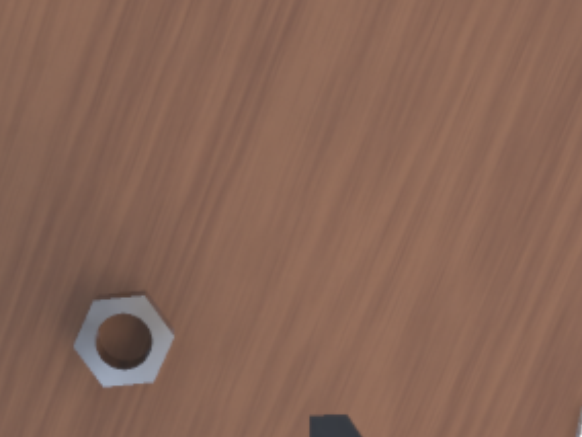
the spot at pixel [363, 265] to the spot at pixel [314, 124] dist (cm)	4.5
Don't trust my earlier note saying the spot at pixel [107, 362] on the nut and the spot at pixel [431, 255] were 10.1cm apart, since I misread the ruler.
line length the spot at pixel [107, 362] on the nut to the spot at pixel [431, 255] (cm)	10.3
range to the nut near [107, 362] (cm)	23.1
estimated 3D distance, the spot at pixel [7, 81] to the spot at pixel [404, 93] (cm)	11.7
